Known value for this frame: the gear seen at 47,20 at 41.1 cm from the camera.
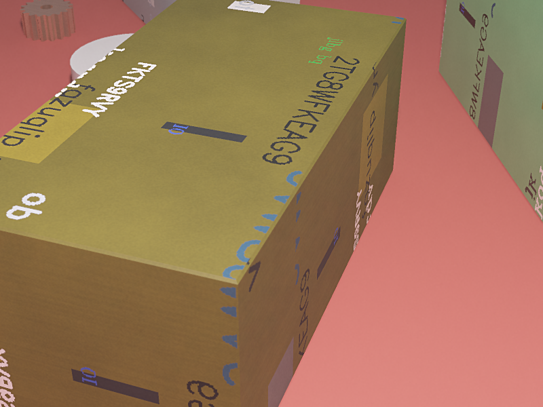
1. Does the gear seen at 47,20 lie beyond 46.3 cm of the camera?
No
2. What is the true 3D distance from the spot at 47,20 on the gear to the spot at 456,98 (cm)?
18.8
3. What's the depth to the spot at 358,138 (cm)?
25.2
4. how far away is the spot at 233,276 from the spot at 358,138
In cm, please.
9
